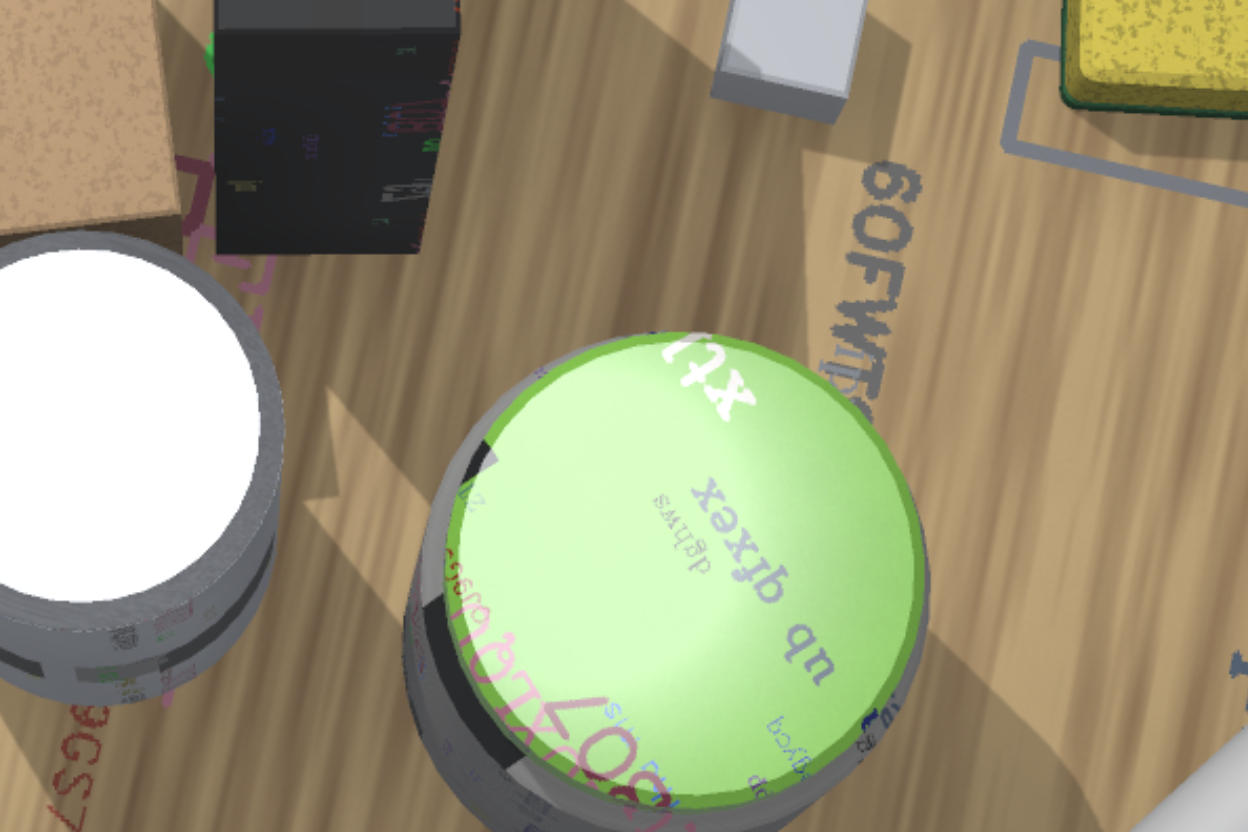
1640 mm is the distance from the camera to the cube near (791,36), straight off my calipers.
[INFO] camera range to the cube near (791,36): 1640 mm
